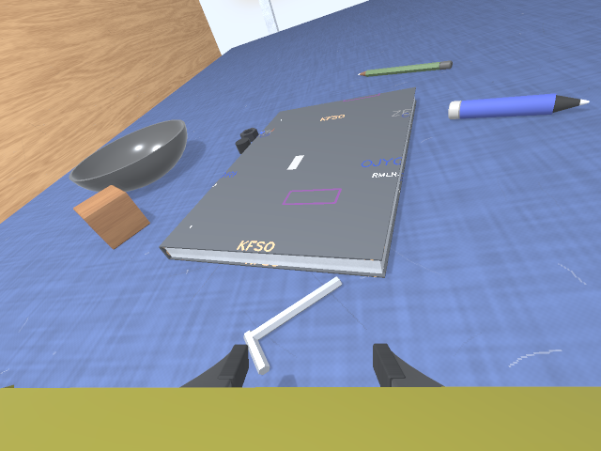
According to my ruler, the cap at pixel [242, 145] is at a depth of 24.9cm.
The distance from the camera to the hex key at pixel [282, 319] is 11.2cm.
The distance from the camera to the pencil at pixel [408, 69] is 28.3cm.
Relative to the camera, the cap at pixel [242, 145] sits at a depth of 24.9cm.
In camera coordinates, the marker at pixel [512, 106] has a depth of 17cm.
